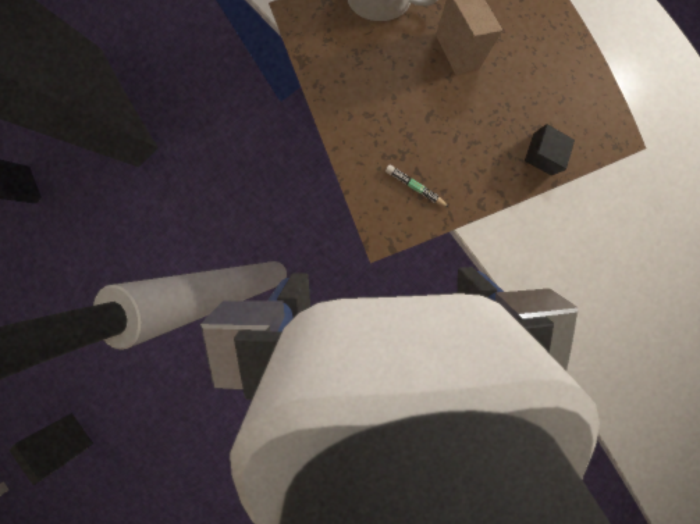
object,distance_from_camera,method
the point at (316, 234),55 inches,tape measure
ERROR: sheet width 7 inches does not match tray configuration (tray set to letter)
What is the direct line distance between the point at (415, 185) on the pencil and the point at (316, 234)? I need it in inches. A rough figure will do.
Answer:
38 inches
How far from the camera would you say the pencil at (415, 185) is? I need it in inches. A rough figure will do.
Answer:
18 inches
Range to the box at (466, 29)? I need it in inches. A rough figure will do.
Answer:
14 inches
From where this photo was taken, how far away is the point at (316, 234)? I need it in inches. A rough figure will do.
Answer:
55 inches
